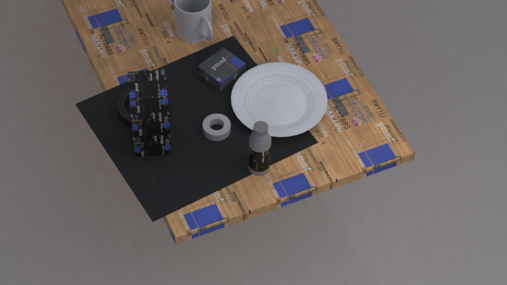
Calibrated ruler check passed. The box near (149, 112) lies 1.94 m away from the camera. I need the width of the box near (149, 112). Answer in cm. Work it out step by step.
Distance from the camera = 194.0 cm (from the question)
Endpoints: (131, 114), (168, 111)
Size in pixels = sqrt((168 - 131)^2 + (114 - 111)^2) = 37 px
Focal length: about 1180 px
Actual size = distance from the camera * size in pixels / focal length = 194.0 * 37 / 1180 = 6.1 cm
